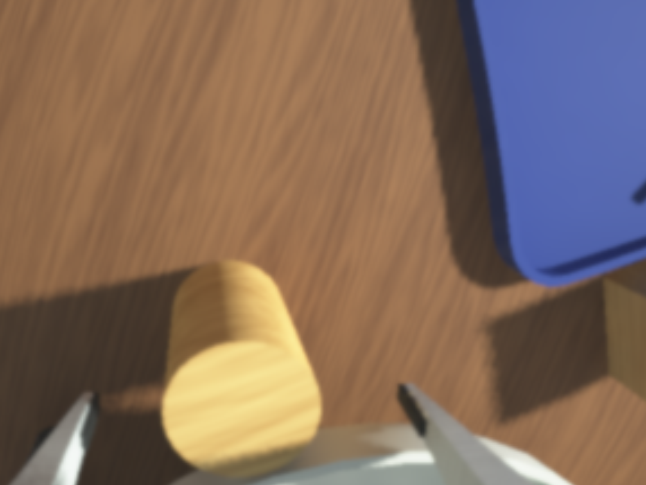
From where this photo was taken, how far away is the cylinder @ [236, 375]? 5.3 in
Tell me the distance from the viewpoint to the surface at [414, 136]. 7.8 in
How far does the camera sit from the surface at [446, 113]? 7.8 in
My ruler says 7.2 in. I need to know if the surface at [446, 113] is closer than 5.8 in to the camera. nope
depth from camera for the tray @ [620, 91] 7.5 in
